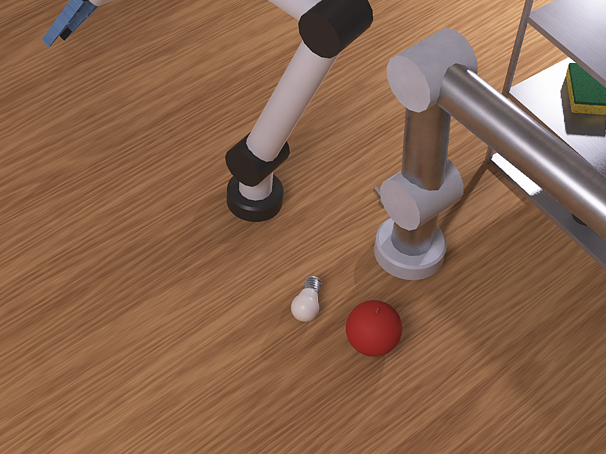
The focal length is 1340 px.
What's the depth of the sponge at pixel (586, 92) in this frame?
2.12 metres

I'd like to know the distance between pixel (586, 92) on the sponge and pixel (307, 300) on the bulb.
0.56 metres

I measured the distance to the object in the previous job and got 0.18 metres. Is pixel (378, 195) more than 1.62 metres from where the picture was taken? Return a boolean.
true

